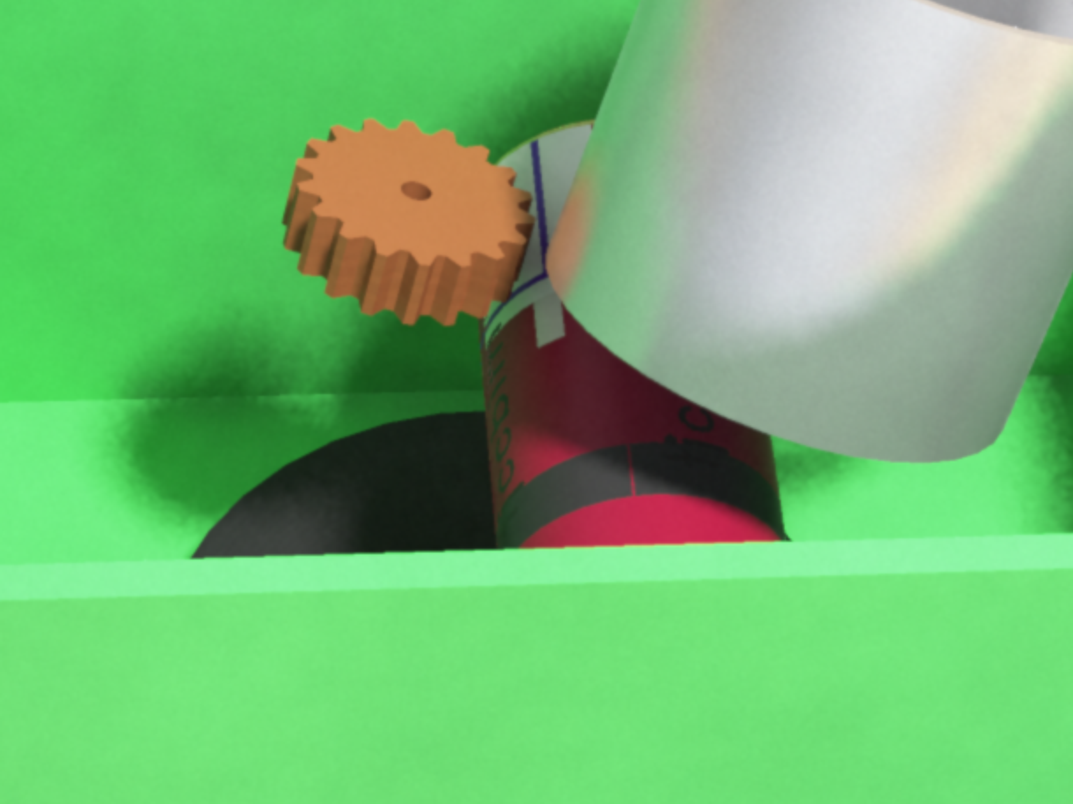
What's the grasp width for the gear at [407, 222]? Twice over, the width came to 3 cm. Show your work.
Physical size ≈ 3.0 cm (from the question)
There's nothing to calculate: the width is 3.0 cm.
